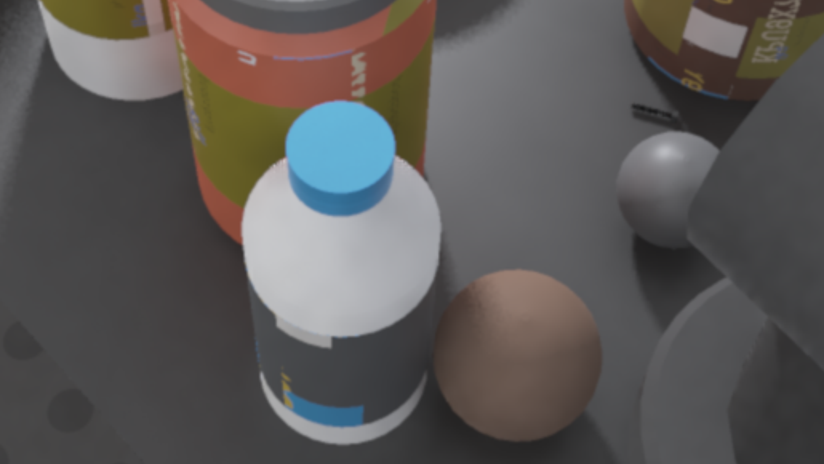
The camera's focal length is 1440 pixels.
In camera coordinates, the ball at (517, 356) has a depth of 459 mm.
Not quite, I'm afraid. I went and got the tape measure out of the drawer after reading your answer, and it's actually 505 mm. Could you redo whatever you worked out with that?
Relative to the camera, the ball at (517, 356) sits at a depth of 505 mm.
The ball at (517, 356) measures 60 mm across.
